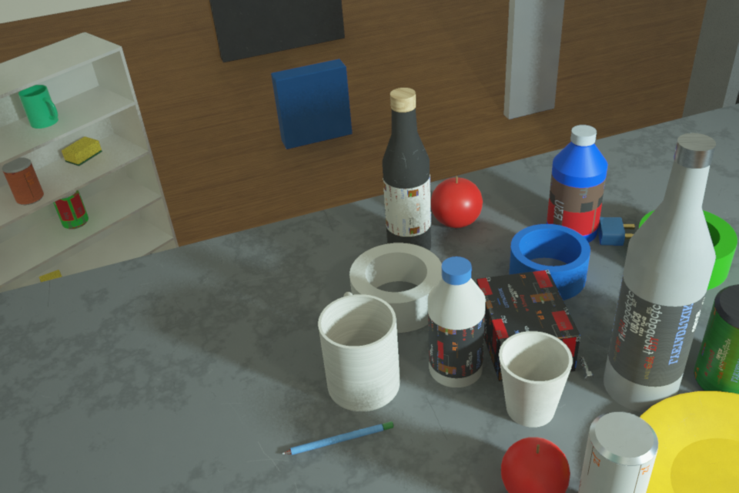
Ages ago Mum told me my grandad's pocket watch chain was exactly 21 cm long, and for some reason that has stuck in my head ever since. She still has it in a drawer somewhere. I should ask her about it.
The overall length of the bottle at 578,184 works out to 14 cm.
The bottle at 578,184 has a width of 7 cm.
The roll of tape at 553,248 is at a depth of 97 cm.
